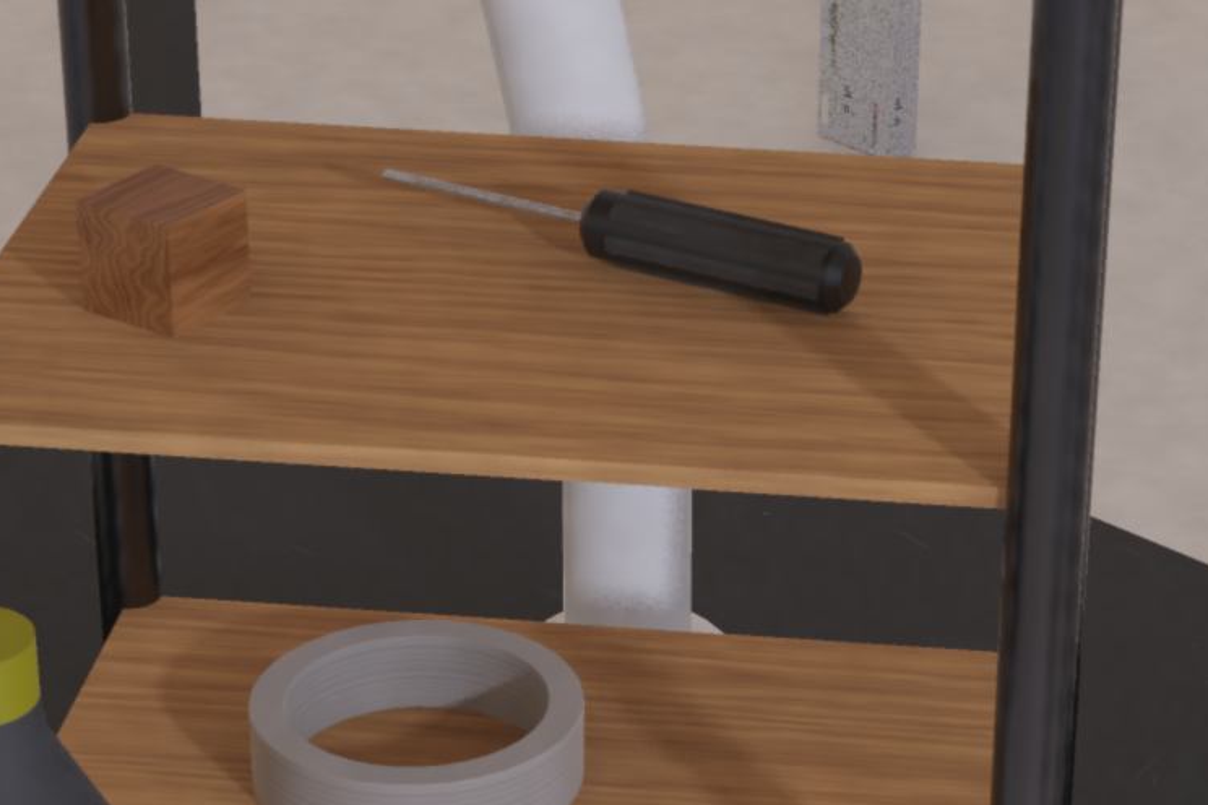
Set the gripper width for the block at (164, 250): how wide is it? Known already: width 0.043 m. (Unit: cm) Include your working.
Actual span ≈ 4.3 cm (given)
So the width is 4.3 cm.
